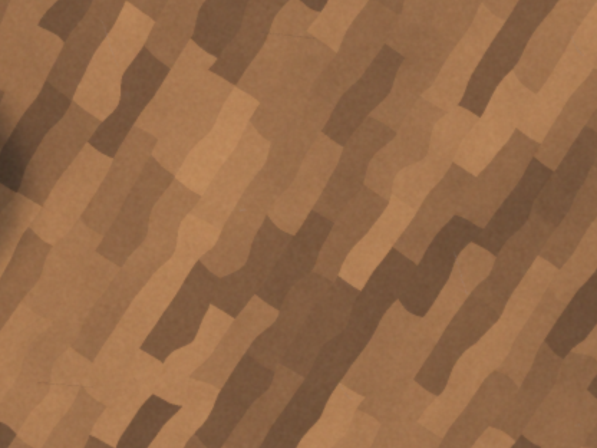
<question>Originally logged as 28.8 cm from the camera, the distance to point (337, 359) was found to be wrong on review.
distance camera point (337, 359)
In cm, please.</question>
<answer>Maybe 31 cm.</answer>
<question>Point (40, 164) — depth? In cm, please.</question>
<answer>It's 29.4 cm away.</answer>
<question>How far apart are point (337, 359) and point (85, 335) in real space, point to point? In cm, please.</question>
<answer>Roughly 11 cm.</answer>
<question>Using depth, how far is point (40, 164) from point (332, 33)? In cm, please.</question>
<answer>Approximately 13.4 cm.</answer>
